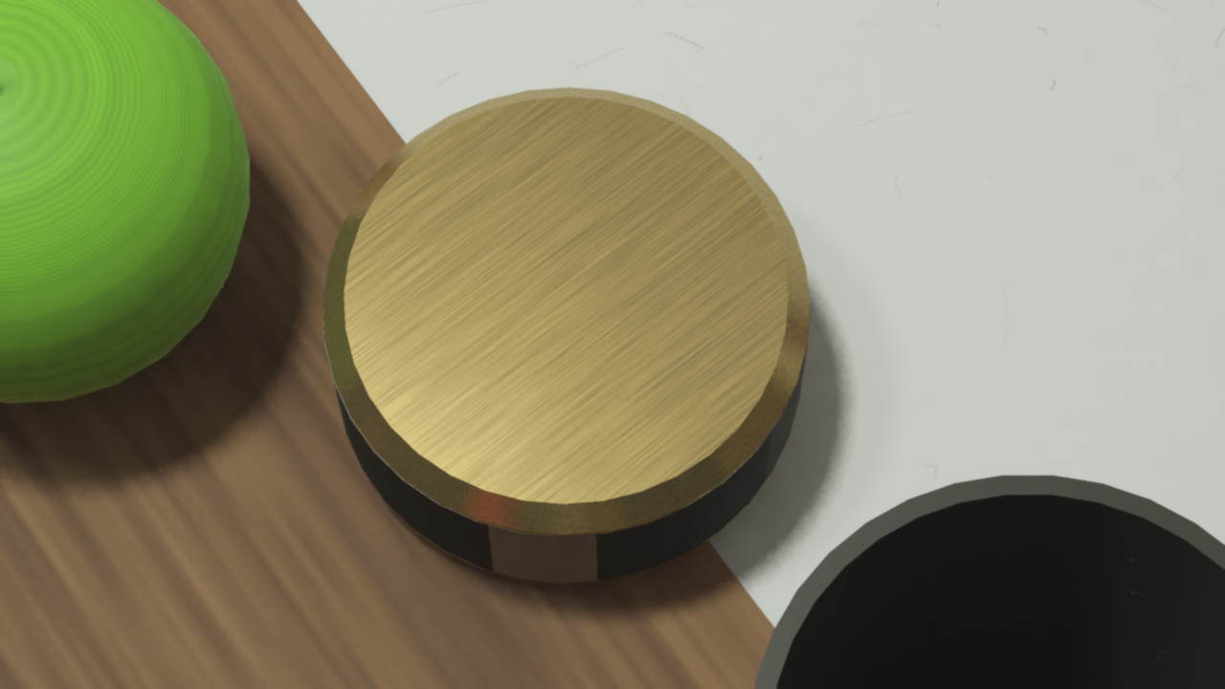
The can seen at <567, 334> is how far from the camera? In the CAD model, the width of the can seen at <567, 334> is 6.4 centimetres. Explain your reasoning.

Real size = 6.4 cm (your figure)
Edges: (336, 390), (806, 279)
Apparent size = sqrt((806 - 336)**2 + (390 - 279)**2) = 483 px
Focal length ~ 2940 px
Distance from the camera = focal length * real size / apparent size = 2940 * 6.4 / 483 = 39.0 cm
